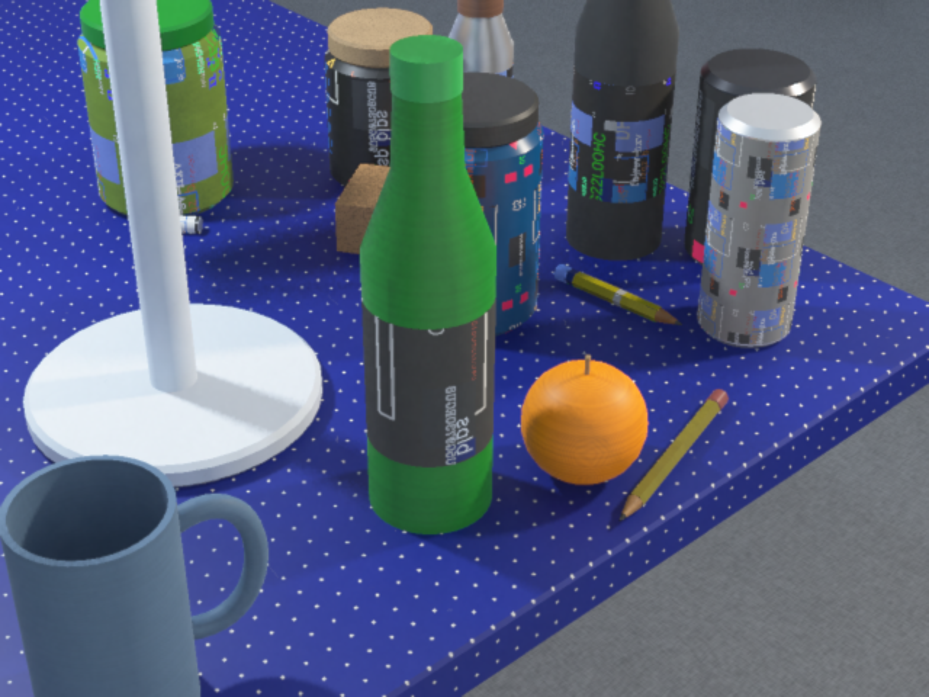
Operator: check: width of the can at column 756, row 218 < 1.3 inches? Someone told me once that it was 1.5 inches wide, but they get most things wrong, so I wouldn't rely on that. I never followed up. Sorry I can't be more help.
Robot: Nope
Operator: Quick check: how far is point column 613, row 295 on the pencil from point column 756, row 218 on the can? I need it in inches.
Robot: 4.4 inches
